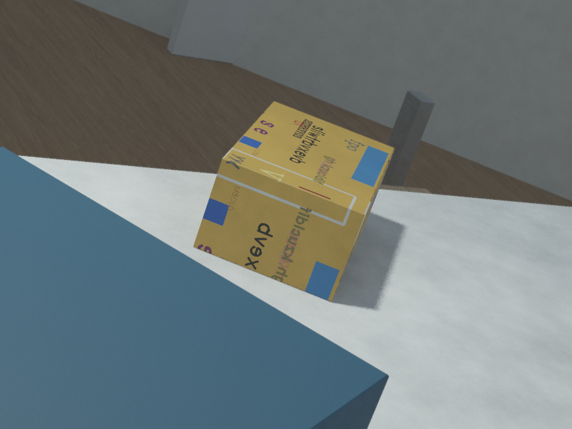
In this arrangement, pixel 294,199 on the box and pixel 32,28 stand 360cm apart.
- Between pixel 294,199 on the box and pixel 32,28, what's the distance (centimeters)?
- 360cm.
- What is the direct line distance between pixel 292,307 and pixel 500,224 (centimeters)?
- 38.4cm.
